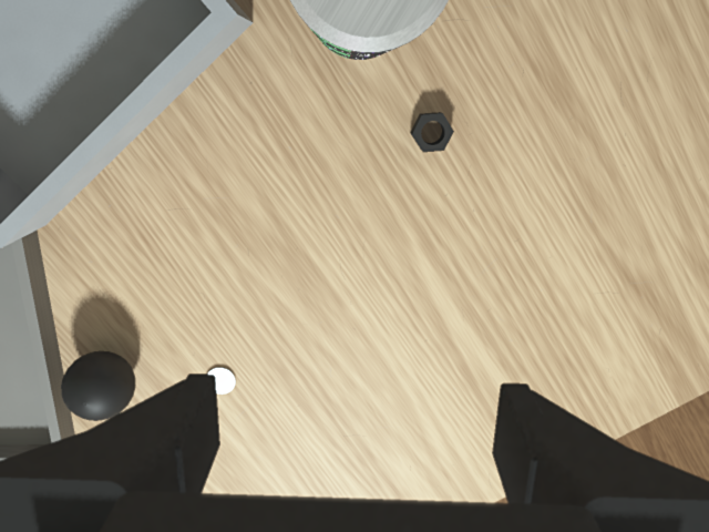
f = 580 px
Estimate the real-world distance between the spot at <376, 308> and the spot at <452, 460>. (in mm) 120
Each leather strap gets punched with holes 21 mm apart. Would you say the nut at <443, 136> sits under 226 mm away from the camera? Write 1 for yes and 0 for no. 0
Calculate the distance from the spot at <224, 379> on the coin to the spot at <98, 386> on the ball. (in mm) 72
